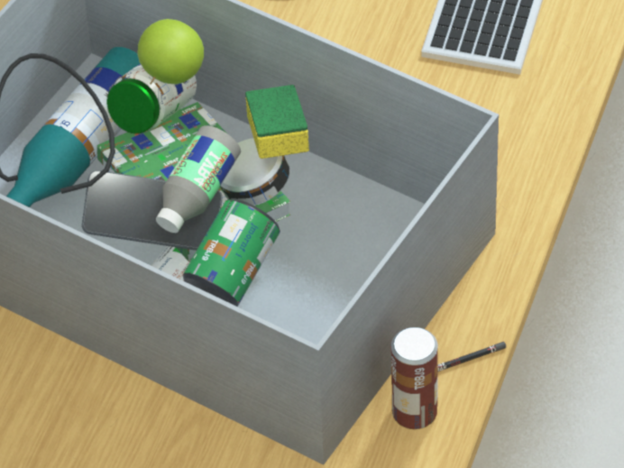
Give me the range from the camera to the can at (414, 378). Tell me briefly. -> Around 11.4 feet.
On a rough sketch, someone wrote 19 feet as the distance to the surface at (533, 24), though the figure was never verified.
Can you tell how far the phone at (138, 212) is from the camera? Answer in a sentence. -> The depth is 11.8 feet.
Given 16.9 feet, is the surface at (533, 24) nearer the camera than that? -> Yes
